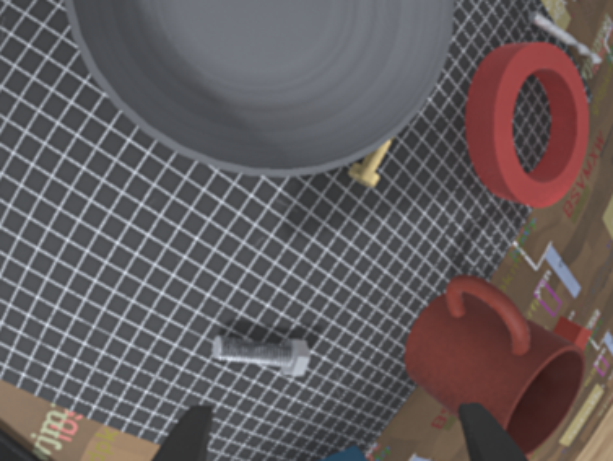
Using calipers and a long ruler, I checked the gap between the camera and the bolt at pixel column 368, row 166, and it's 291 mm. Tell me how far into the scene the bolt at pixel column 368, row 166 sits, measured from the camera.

291 mm

